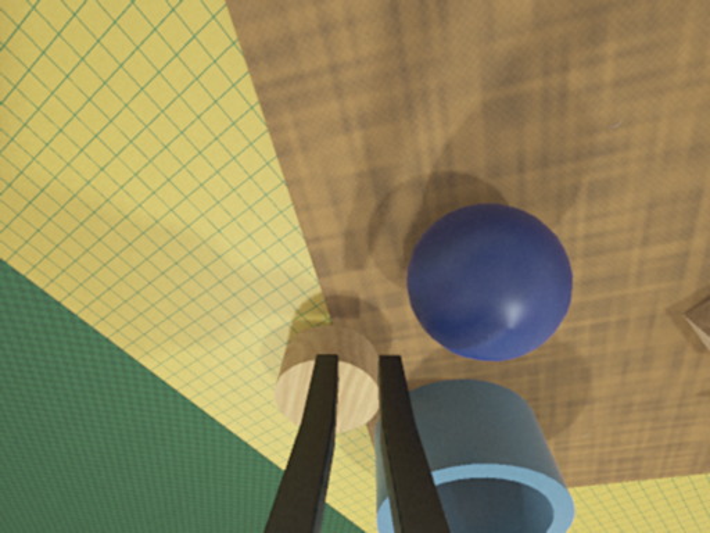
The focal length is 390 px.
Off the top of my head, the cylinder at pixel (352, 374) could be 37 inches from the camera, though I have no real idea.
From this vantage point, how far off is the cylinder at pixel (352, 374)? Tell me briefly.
It's 7 inches away.
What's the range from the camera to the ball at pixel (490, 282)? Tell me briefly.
Somewhere near 5 inches.
